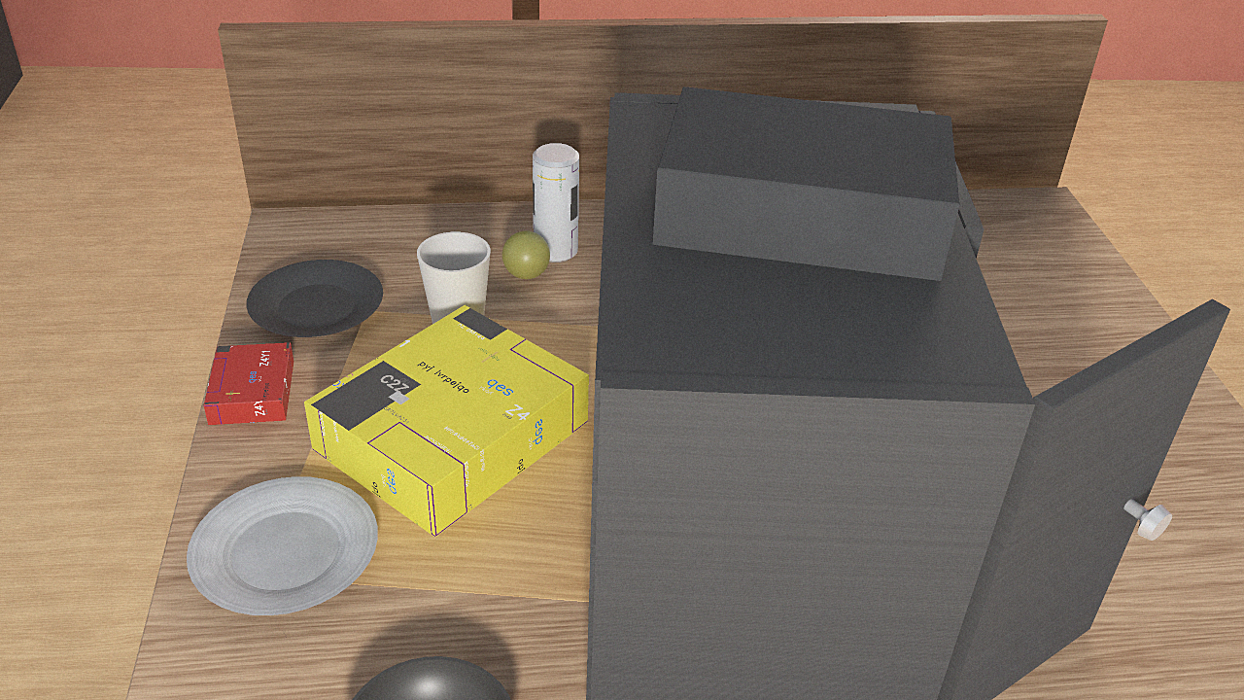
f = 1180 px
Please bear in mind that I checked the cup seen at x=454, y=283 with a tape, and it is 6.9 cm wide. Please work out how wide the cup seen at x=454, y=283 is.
6.9 cm
